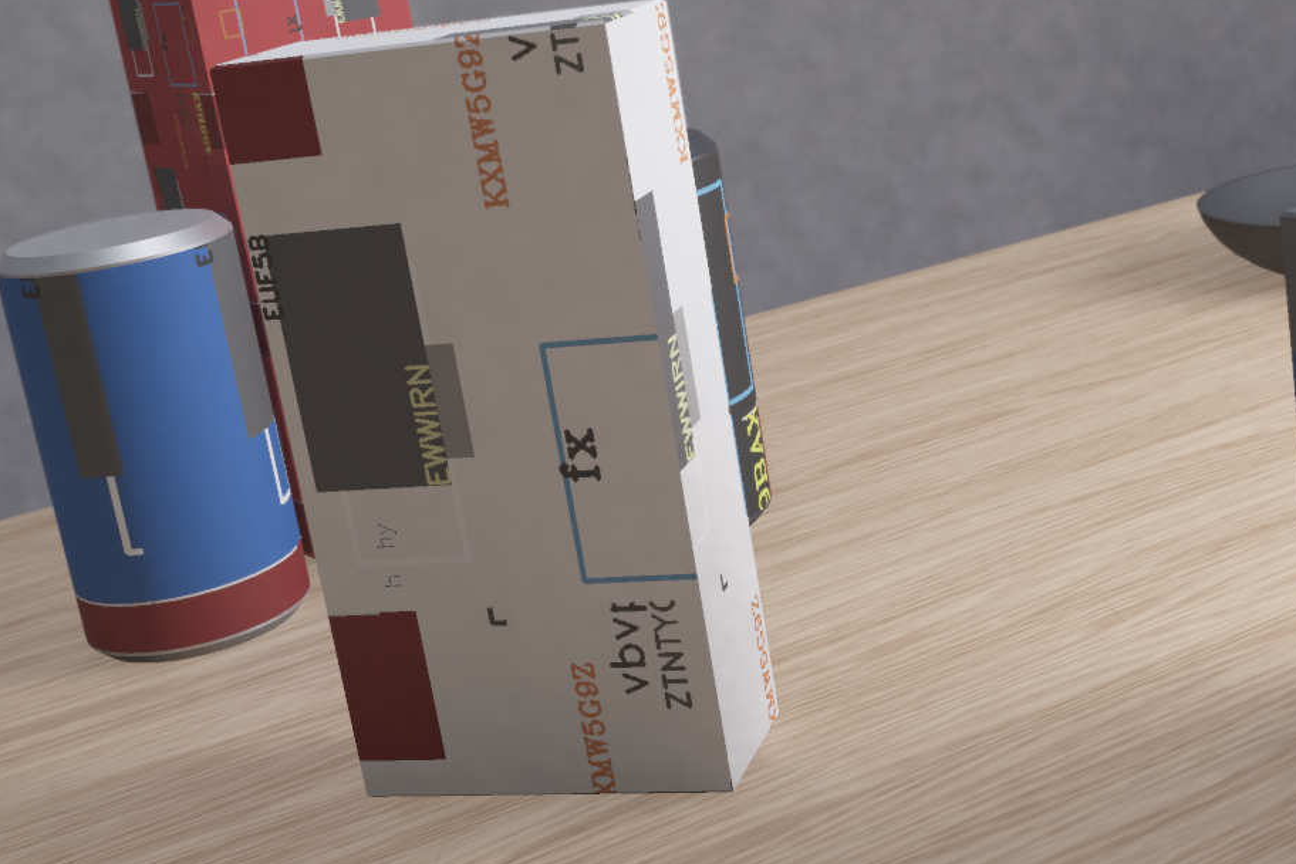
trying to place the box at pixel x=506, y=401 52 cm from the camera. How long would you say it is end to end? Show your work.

Distance ≈ 44.2 cm
Edges: (436, 26), (558, 793)
Size in the image = sqrt((558 - 436)^2 + (793 - 26)^2) = 777 px
Focal length ≈ 2000 px
Real size = distance * size in the image / focal length = 44.2 * 777 / 2000 = 17.2 cm
